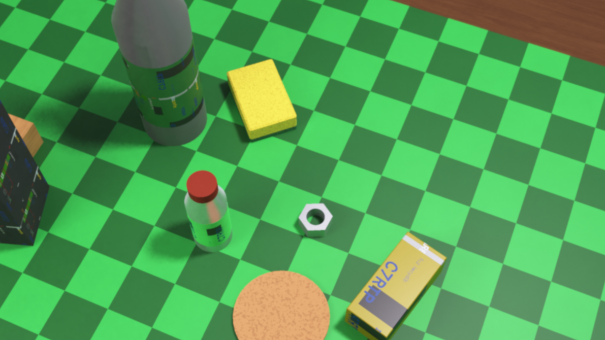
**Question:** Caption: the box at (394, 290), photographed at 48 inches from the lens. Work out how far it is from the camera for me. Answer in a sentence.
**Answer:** It's 48 inches away.

